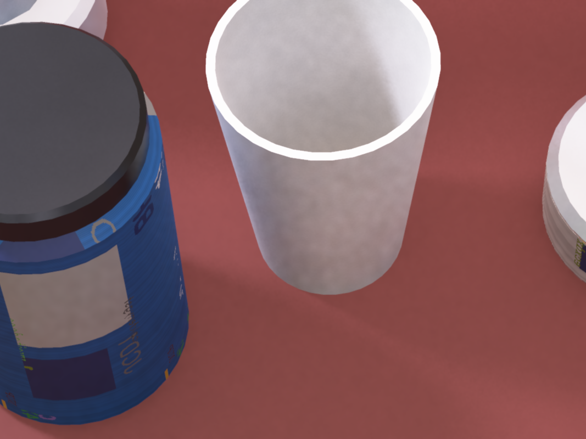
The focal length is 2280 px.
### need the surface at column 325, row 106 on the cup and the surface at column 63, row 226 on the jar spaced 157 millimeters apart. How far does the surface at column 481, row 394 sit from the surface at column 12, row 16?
The distance is about 227 millimeters.

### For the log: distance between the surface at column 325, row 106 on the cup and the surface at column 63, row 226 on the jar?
It's about 159 millimeters.

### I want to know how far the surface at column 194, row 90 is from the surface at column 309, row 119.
That's roughly 68 millimeters.

